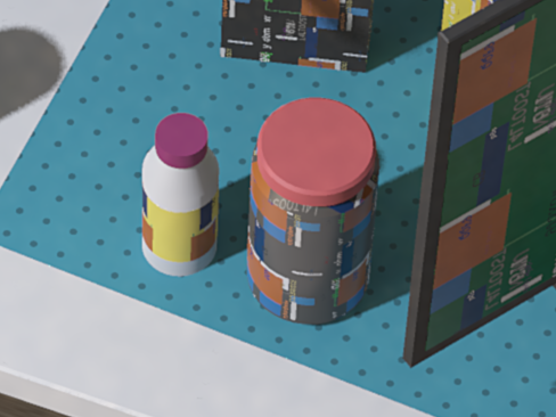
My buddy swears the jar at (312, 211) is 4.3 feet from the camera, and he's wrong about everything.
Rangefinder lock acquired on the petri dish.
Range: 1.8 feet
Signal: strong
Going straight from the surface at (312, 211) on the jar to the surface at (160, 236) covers 0.4 feet.
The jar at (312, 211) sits 7.4 feet from the camera.
